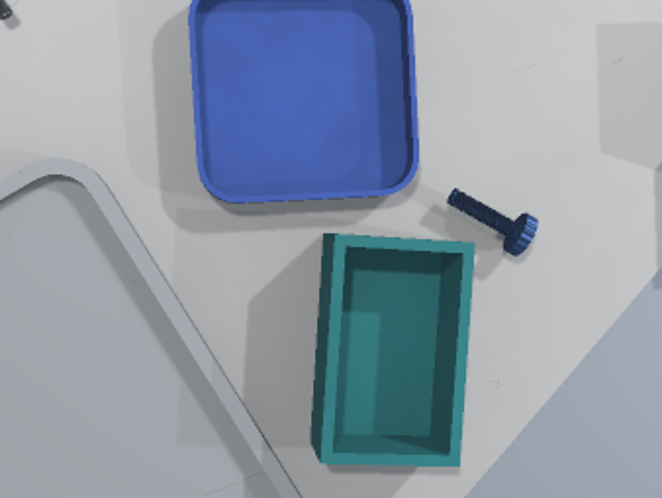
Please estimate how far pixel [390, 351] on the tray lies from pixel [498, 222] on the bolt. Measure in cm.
7.3
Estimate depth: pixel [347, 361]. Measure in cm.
36.7
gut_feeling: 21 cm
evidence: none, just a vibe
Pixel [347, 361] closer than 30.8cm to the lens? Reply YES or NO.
NO
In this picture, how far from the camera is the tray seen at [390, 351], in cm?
37
